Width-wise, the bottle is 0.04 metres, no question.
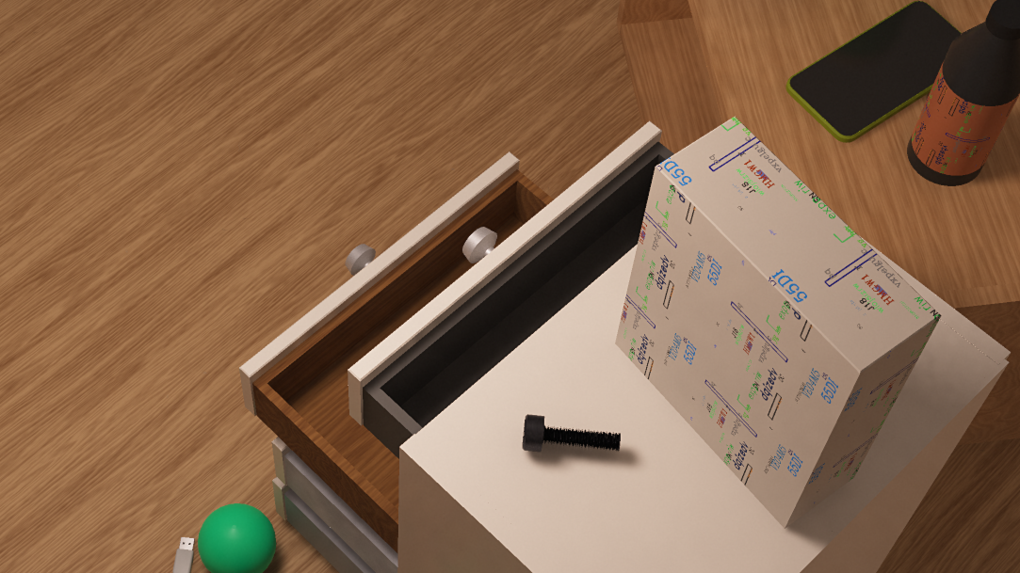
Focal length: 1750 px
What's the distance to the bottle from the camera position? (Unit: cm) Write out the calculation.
Real span ≈ 4.0 cm (given)
Opposite edges: (939, 72), (1011, 108)
Span in the image = sqrt((1011 - 939)^2 + (108 - 72)^2) = 80 px
Depth = focal length * real span / span in the image = 1750 * 4.0 / 80 = 87.5 cm
